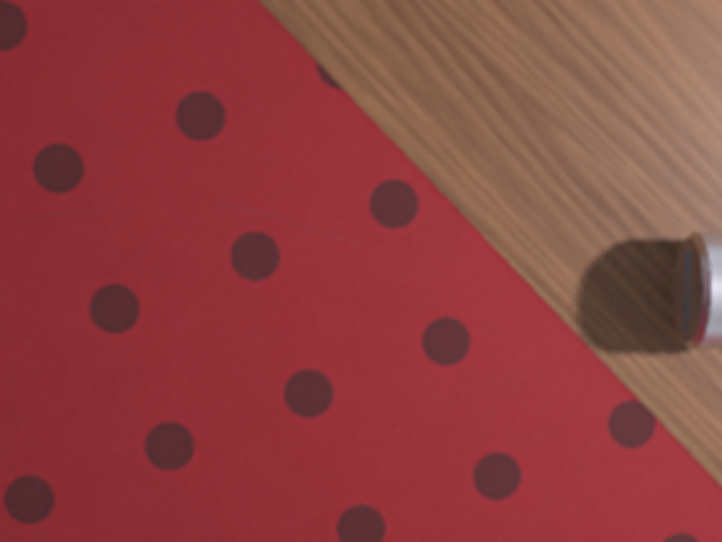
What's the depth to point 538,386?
That's 26 cm.
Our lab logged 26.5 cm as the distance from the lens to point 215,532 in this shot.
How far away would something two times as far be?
It works out to 53 cm.
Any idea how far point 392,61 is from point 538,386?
Straight line: 9.7 cm.
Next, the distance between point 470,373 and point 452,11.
Straight line: 9.8 cm.
